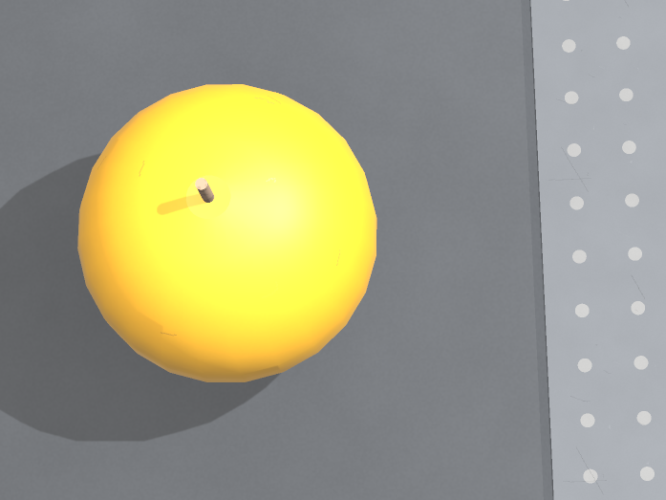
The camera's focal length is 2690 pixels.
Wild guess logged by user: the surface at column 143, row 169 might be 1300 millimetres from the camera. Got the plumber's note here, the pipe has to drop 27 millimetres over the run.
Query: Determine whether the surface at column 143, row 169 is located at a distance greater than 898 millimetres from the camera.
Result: nope
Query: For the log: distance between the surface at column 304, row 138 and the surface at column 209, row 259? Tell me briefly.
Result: That's roughly 34 millimetres.
